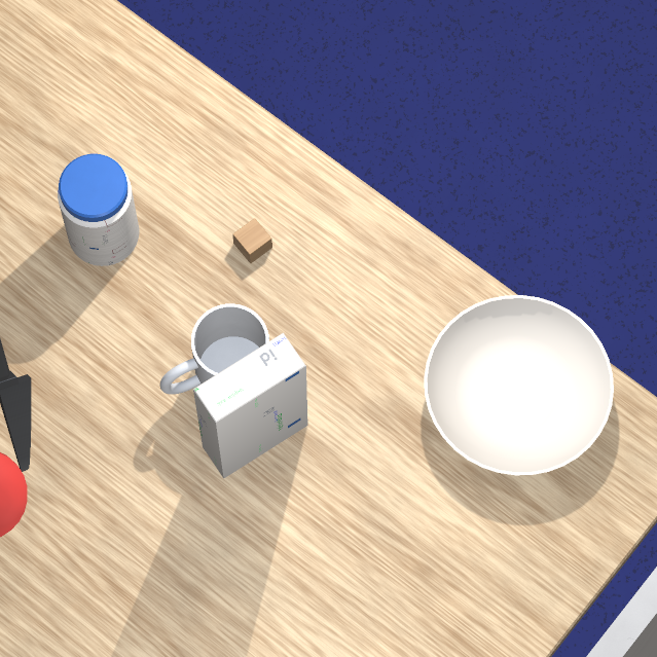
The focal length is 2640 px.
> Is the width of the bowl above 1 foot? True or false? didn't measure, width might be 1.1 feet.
false
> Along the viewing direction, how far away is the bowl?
8 feet
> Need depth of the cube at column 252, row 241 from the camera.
8.1 feet
